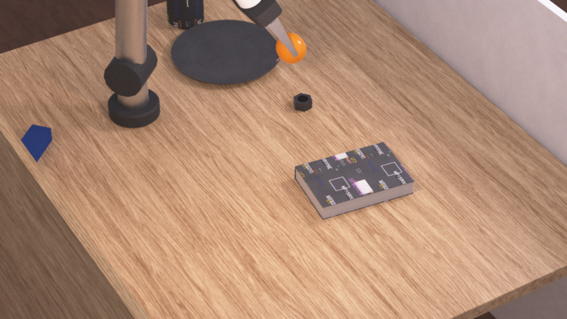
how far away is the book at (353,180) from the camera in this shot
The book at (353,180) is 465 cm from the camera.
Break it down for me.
Depth = 465.0 cm (from the question)
There's nothing to calculate: the depth is 465.0 cm.
